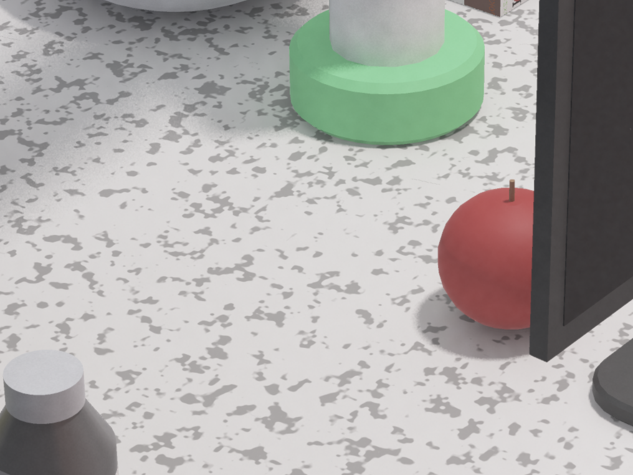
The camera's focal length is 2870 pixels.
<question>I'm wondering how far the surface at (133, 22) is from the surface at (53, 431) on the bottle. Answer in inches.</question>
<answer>From the surface at (53, 431) on the bottle to the surface at (133, 22) it is 20.3 inches.</answer>
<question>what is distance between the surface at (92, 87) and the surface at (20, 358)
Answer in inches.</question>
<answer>A string stretched from the surface at (92, 87) to the surface at (20, 358) would measure 16.8 inches.</answer>
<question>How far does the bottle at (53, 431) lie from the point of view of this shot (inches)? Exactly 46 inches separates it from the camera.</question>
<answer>The depth of the bottle at (53, 431) is 46 inches.</answer>
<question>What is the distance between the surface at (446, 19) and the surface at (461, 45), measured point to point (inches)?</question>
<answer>Between the surface at (446, 19) and the surface at (461, 45), the distance is 1.3 inches.</answer>
